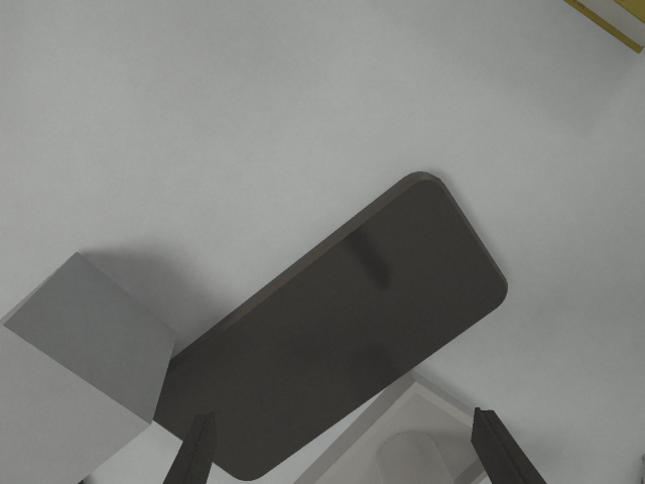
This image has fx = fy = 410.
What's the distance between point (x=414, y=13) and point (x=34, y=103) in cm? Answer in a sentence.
Measured in 3D, the distance from point (x=414, y=13) to point (x=34, y=103) is 12.8cm.
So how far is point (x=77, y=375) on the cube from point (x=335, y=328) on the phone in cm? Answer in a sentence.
The segment joining point (x=77, y=375) on the cube and point (x=335, y=328) on the phone has a length of 9.3cm.
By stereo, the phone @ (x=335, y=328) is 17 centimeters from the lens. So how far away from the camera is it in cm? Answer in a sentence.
Seen from the camera, the phone @ (x=335, y=328) lies at a depth of 17cm.
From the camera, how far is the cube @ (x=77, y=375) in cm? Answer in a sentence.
The cube @ (x=77, y=375) has a depth from the camera of 11.4cm.
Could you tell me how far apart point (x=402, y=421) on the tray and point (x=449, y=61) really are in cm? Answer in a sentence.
The straight-line distance between point (x=402, y=421) on the tray and point (x=449, y=61) is 16.2cm.
